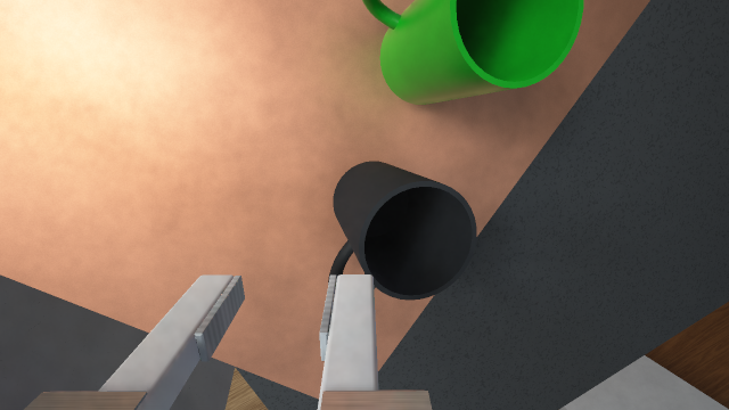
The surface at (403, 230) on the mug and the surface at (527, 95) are 7 in apart.
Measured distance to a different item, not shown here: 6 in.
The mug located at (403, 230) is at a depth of 10 in.
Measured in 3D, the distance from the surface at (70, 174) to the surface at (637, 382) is 71 in.
